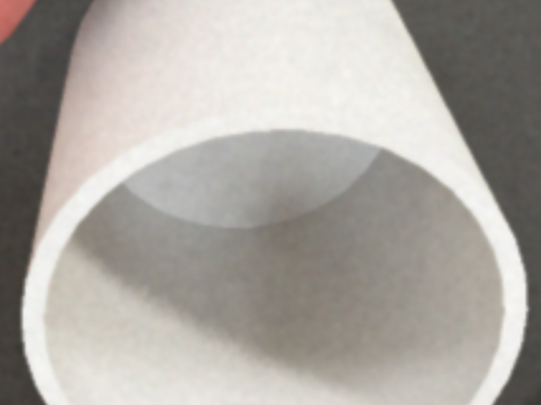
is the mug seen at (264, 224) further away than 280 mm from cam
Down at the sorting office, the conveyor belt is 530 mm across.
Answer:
No
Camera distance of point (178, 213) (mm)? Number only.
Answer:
234
